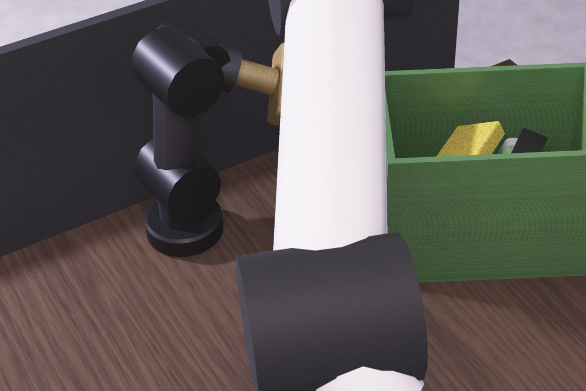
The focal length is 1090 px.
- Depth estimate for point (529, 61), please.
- Approximately 2.96 meters.
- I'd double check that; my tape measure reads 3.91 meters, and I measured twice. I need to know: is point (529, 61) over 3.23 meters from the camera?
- yes
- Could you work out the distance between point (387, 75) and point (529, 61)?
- It comes to 2.03 meters.
